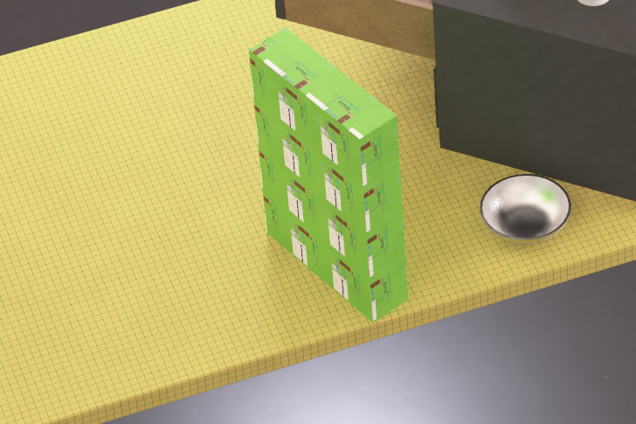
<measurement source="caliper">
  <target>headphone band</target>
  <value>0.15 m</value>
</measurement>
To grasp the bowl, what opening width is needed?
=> roughly 0.11 m
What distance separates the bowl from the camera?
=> roughly 4.46 m
